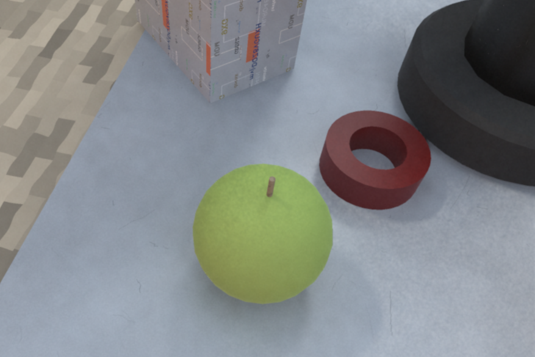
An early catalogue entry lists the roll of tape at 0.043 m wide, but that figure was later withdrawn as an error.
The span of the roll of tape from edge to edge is 0.056 m.
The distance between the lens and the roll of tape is 0.28 m.
